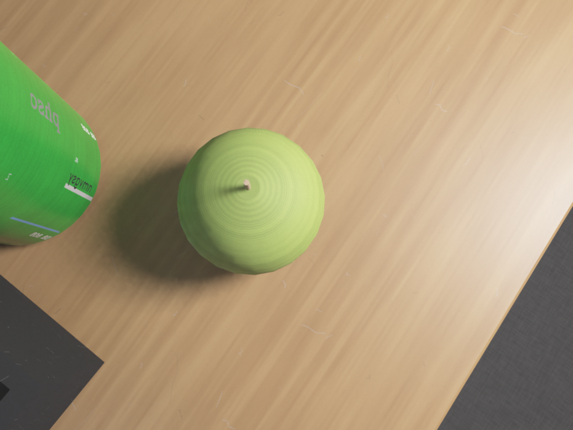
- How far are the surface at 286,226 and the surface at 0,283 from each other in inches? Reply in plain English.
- The distance is about 6.2 inches.
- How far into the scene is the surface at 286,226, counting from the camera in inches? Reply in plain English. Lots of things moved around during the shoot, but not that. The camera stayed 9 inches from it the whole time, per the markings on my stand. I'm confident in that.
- The answer is 9 inches.
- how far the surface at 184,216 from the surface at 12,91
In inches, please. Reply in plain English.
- I get 3.3 inches.
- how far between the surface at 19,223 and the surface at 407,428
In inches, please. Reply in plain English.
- Straight line: 8.6 inches.
